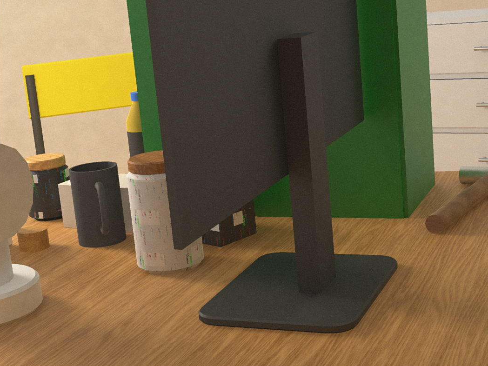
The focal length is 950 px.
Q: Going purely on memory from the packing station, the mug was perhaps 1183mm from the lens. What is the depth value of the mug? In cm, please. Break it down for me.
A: Real span ≈ 6.6 cm
Opposite edges: (74, 207), (121, 201)
Span in pixels = √((121 − 74)² + (207 − 201)²) = 47 px
Distance = focal length × real span ÷ span in pixels = 950 × 6.6 ÷ 47 = 133.4 cm
